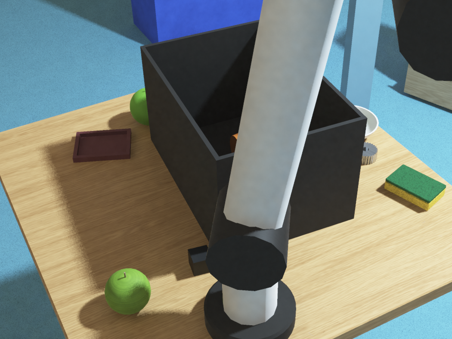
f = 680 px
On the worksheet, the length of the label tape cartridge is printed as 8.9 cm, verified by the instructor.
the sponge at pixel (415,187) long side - 9.8 cm
